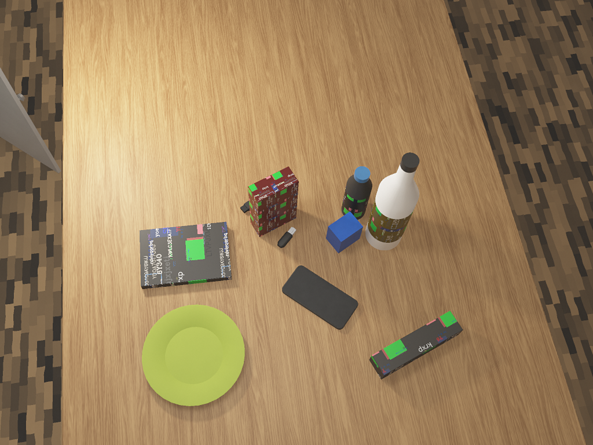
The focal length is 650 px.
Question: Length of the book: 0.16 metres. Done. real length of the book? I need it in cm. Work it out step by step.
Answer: Physical size ≈ 16.0 cm (as stated)
There's nothing to calculate: the length is 16.0 cm.
